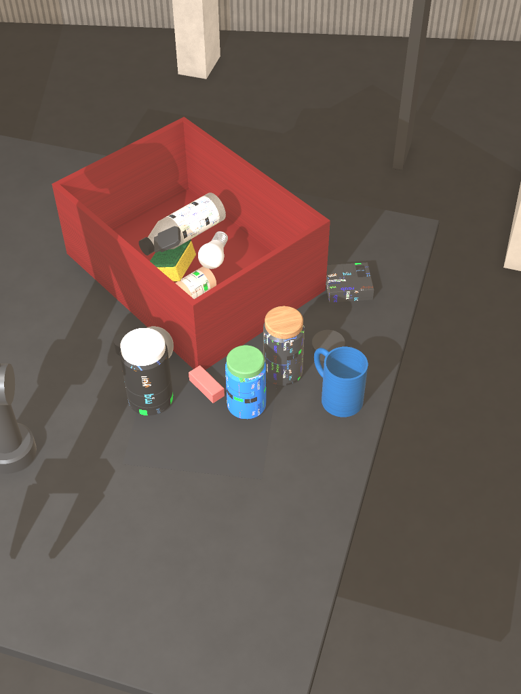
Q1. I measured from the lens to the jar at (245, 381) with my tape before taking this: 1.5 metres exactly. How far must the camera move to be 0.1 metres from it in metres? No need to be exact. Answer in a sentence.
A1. That comes to 1.4 metres.

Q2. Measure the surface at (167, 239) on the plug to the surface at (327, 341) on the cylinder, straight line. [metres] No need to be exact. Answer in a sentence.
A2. It comes to 0.3 metres.

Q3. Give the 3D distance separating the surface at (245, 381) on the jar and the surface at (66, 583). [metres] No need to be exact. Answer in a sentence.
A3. I get 0.4 metres.

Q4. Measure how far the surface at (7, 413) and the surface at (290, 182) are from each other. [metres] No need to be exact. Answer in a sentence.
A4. It comes to 2 metres.

